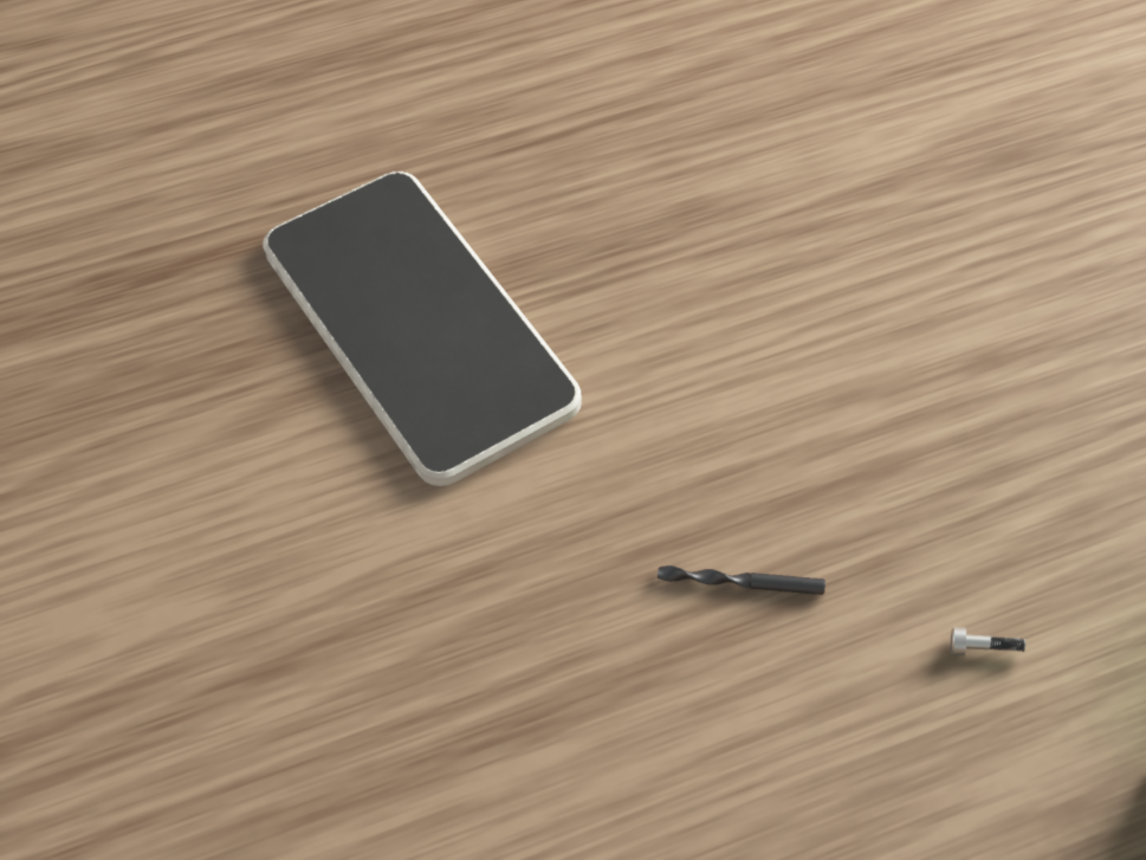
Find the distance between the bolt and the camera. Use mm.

659mm

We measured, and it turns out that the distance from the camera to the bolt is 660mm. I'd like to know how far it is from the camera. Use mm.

660mm

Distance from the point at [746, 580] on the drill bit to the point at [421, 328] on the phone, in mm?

164mm

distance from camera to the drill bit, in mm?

677mm

